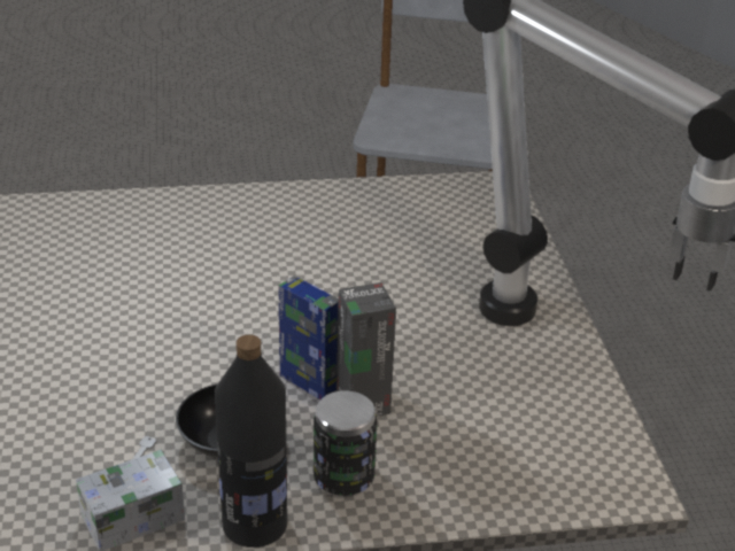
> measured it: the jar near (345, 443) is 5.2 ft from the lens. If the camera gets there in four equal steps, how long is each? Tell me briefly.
That would be 1.3 ft.
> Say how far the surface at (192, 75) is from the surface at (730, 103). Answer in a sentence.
The straight-line distance between the surface at (192, 75) and the surface at (730, 103) is 11.3 ft.
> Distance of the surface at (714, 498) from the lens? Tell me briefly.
The depth of the surface at (714, 498) is 9.6 ft.
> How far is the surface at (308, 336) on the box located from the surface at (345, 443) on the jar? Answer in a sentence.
From the surface at (308, 336) on the box to the surface at (345, 443) on the jar it is 0.7 ft.
